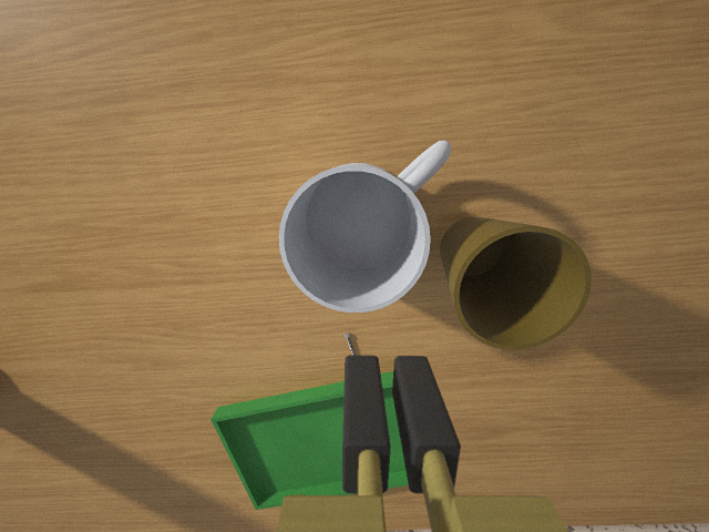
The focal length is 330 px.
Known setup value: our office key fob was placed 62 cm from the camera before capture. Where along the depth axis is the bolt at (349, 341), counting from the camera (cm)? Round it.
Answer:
Approximately 30 cm.
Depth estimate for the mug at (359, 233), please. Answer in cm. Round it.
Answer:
It's about 27 cm away.
